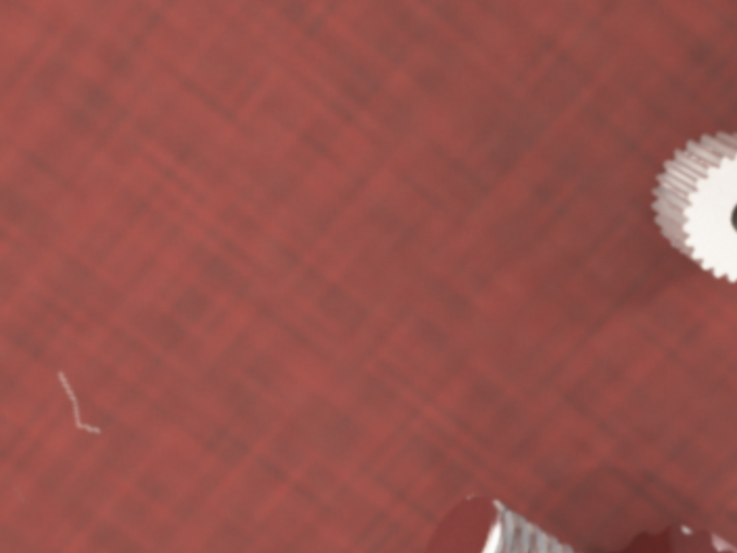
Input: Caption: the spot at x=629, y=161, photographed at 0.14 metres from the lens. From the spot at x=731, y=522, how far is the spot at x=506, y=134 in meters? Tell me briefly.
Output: It comes to 0.063 metres.
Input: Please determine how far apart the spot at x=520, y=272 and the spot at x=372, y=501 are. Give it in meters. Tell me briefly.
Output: Straight line: 0.037 metres.
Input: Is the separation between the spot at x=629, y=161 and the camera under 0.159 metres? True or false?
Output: true
